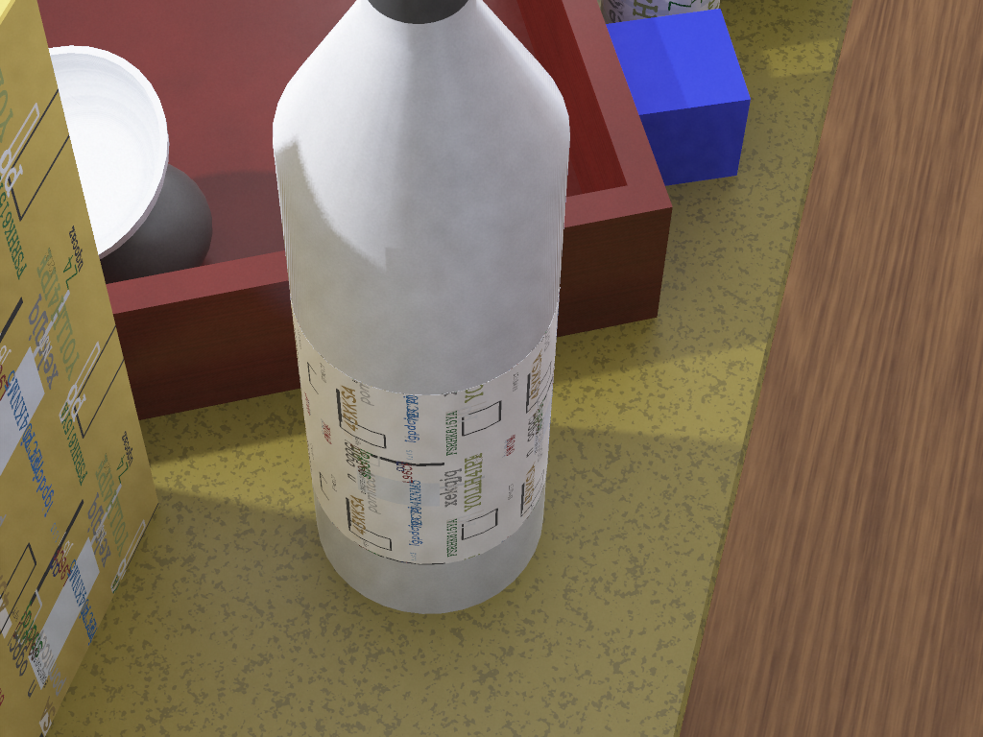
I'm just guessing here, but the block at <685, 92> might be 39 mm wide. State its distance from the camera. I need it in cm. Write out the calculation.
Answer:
Actual size: about 4.8 cm
Edges: (637, 111), (742, 76)
Apparent size = sqrt((742 - 637)^2 + (111 - 76)^2) = 111 px
Focal length: about 2120 px
Distance = focal length * actual size / apparent size = 2120 * 4.8 / 111 = 91.7 cm
